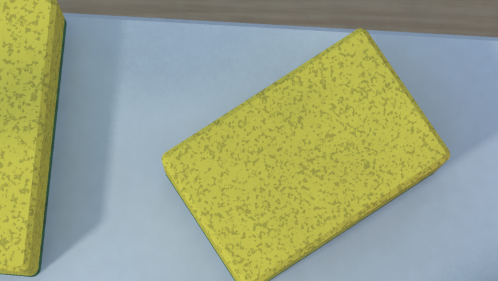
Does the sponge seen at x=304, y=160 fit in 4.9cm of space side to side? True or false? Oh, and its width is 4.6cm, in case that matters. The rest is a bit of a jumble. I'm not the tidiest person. True
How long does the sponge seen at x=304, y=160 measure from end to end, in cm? 7cm
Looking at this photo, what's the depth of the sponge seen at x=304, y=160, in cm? 38.1cm
